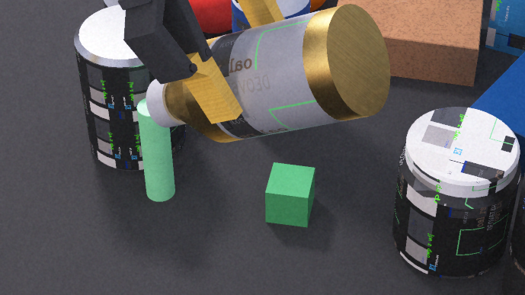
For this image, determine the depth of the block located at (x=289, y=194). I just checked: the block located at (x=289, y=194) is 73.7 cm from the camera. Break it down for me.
Depth = 73.7 cm (from the question)
Answer: 73.7 cm
